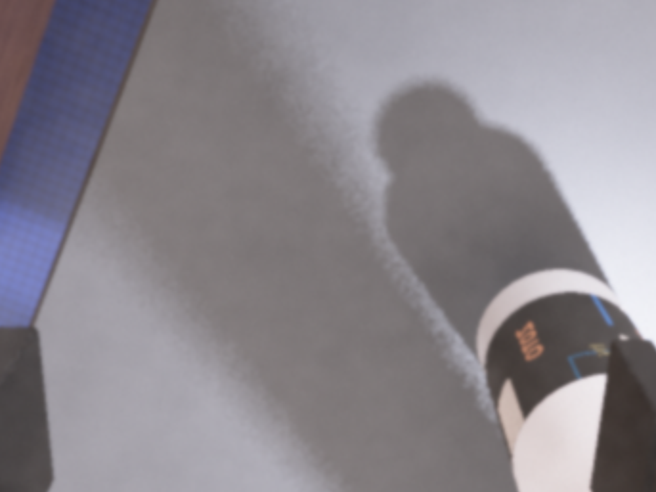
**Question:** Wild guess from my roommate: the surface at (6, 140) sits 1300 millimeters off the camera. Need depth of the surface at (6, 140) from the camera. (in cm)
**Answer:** around 106.4 cm

